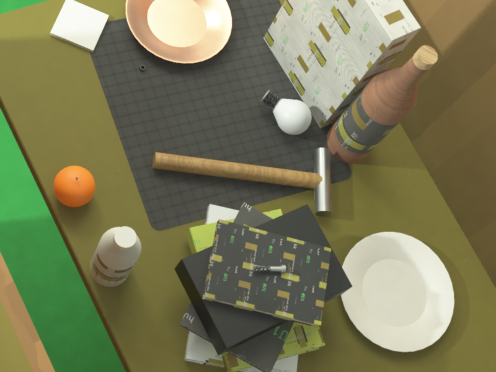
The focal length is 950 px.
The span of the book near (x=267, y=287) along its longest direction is 0.17 m.
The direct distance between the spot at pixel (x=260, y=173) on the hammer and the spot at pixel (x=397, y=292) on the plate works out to 0.29 m.
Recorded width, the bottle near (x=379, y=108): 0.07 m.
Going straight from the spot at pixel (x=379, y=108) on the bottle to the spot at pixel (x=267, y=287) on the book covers 0.31 m.
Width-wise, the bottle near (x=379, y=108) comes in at 0.07 m.
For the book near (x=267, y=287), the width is 0.11 m.
